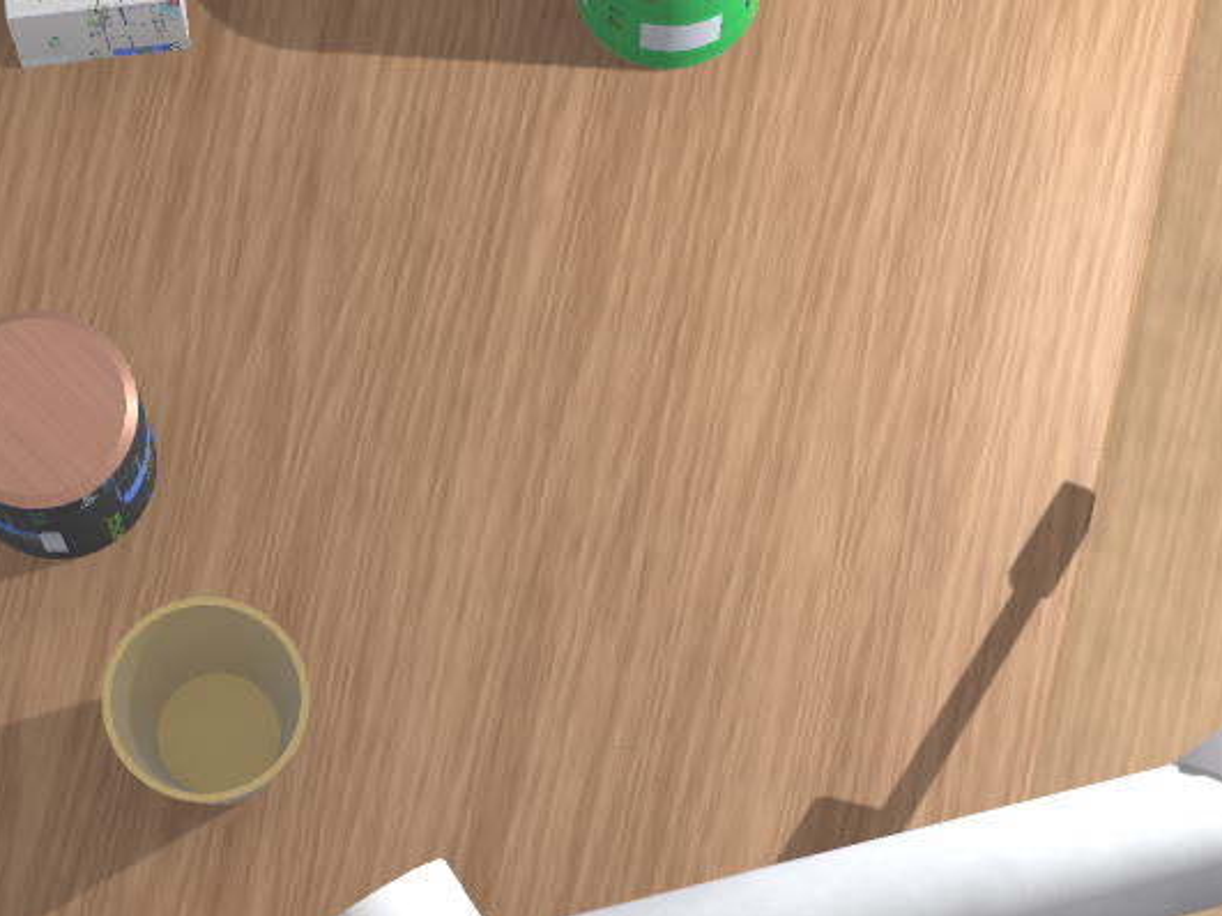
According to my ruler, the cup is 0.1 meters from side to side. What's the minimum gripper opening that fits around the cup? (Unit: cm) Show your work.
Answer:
Real size ~ 10.0 cm (given)
No estimate is needed, so the answer is 10.0 cm.
